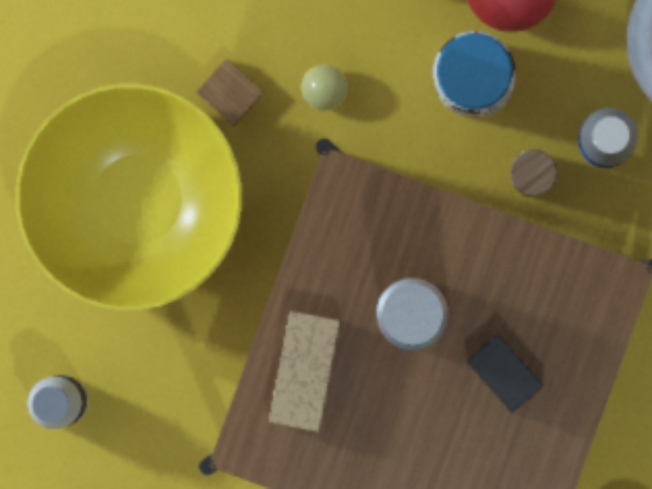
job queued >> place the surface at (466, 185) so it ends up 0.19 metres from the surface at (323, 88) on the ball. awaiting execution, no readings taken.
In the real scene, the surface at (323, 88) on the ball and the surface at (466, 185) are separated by 0.15 metres, point to point.
